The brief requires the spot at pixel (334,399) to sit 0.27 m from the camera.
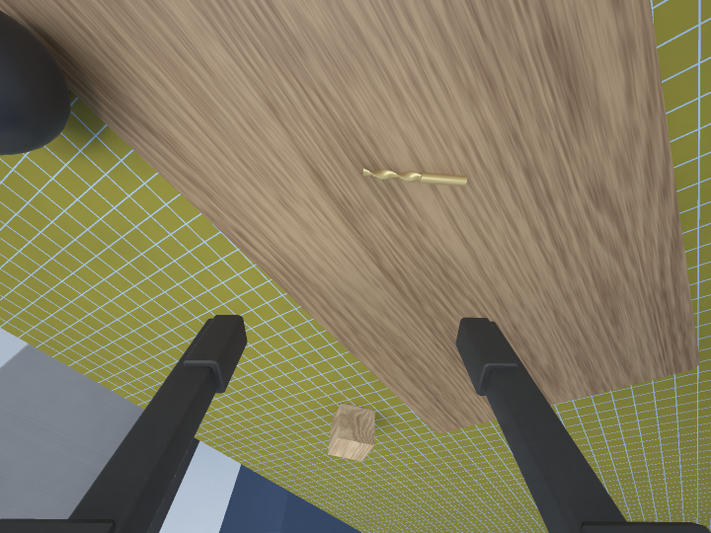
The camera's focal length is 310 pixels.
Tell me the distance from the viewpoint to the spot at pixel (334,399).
0.349 m.

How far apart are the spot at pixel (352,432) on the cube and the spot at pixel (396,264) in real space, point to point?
0.207 m.

